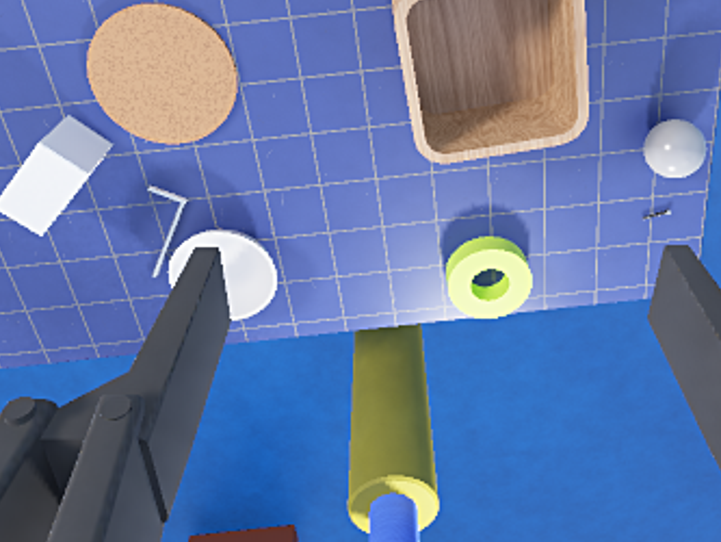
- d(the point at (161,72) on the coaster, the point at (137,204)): 11.3 cm.
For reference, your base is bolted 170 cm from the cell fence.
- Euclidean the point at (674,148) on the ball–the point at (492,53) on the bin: 14.5 cm.
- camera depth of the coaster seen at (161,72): 46.7 cm.
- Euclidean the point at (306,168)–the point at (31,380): 132.5 cm.
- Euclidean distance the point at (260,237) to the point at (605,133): 28 cm.
